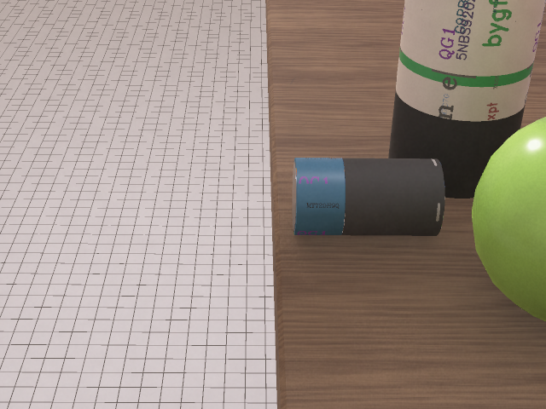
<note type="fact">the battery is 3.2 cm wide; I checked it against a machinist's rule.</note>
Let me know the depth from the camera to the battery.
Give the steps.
Actual size ~ 3.2 cm, as given
Opposite edges: (368, 234), (369, 158)
Size in the image = sqrt((369 - 368)**2 + (234 - 158)**2) = 76 px
Focal length ~ 840 px
Distance from the camera = focal length * actual size / size in the image = 840 * 3.2 / 76 = 35.4 cm
